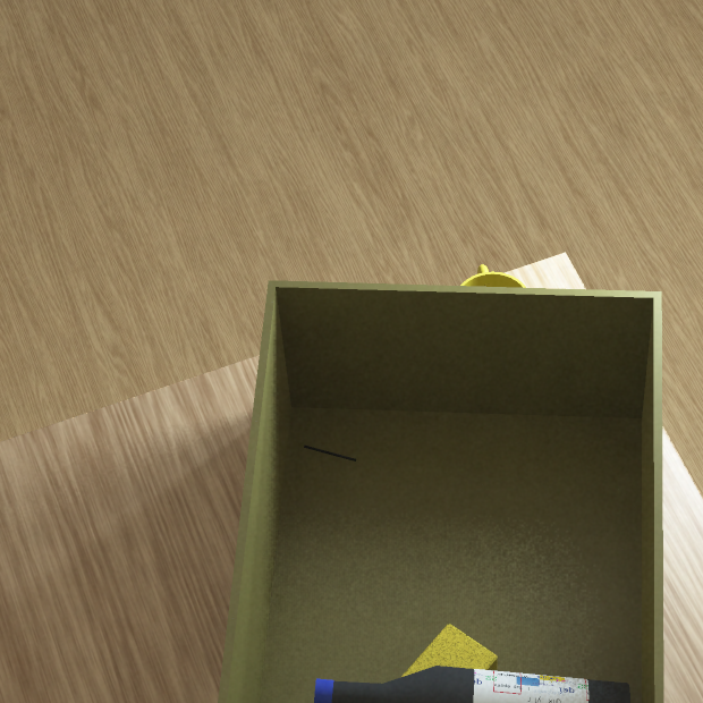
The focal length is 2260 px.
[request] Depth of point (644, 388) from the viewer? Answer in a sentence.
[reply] It's 2.4 m away.
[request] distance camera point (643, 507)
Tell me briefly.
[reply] Looks like 2.3 m.
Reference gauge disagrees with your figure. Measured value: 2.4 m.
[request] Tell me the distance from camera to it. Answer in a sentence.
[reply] No need to estimate: it's 2.4 m.
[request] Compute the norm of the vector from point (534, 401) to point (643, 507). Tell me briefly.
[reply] Straight line: 0.2 m.
